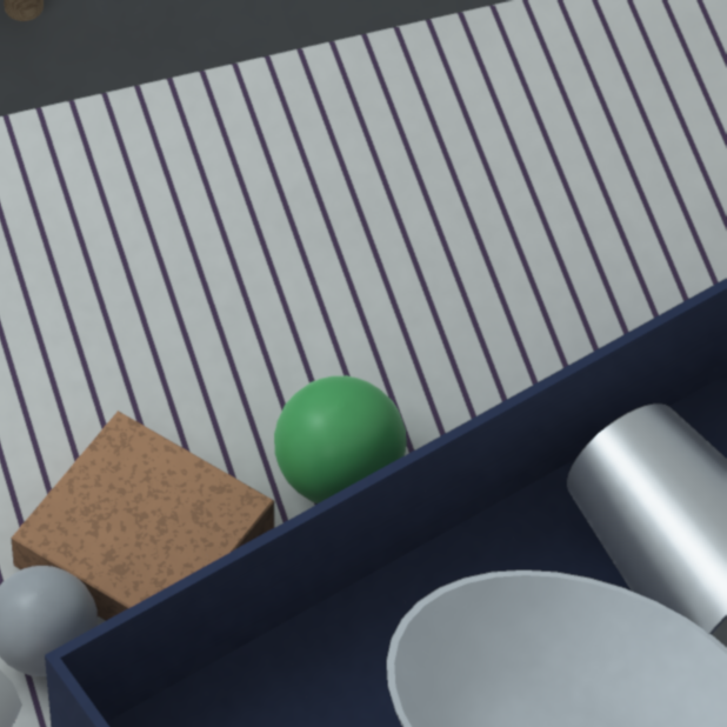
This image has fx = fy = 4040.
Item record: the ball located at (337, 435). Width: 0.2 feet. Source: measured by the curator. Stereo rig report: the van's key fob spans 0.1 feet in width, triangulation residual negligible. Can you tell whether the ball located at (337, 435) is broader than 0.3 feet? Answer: nope
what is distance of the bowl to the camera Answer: 5.9 feet
